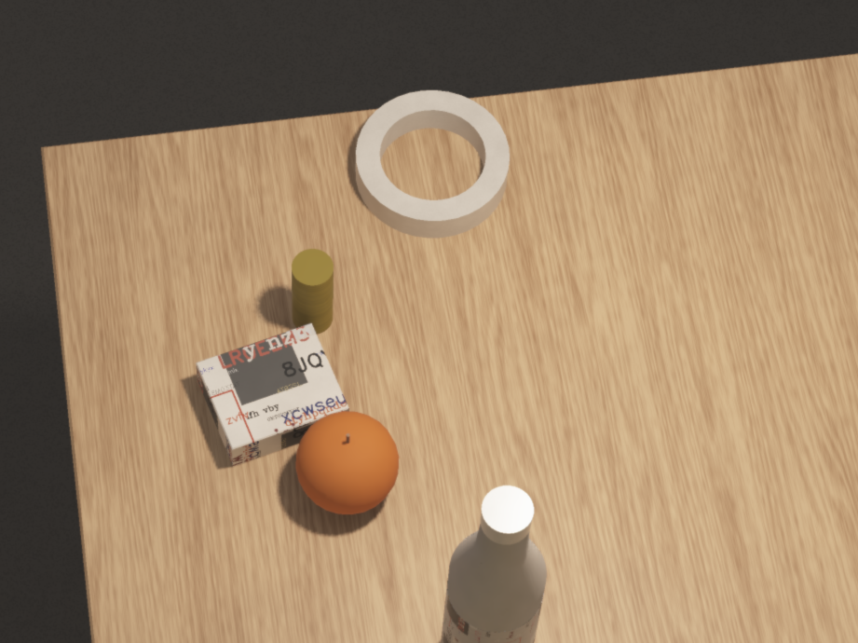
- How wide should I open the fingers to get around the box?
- 0.09 m
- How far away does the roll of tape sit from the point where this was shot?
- 1.92 m
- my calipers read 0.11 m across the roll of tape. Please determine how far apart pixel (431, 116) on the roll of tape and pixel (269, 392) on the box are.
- 0.26 m
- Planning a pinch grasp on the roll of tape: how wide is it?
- 0.11 m
